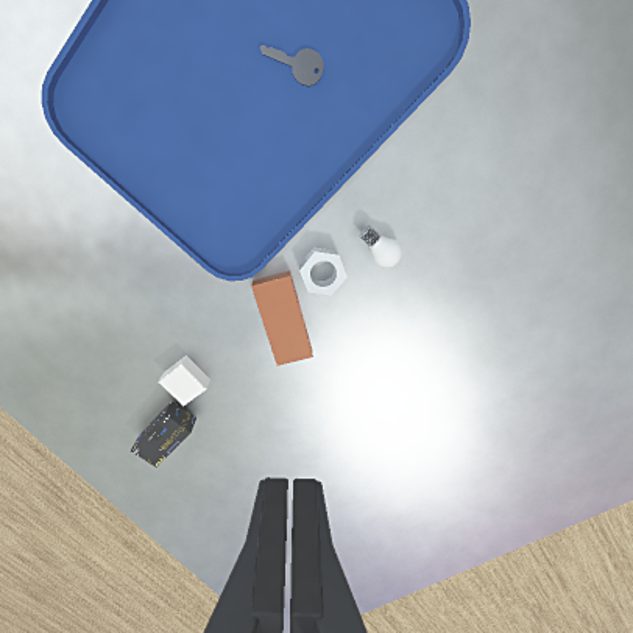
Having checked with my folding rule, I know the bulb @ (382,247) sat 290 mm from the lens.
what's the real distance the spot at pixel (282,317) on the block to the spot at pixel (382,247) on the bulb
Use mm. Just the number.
91

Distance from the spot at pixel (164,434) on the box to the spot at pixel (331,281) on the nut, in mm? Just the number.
193

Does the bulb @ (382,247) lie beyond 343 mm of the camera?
no

